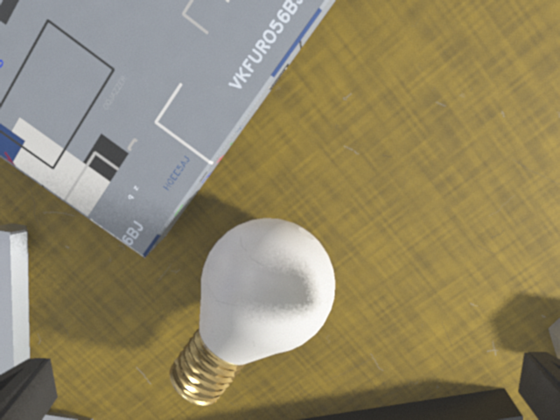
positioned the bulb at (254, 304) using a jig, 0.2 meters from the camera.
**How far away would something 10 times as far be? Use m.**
2 meters

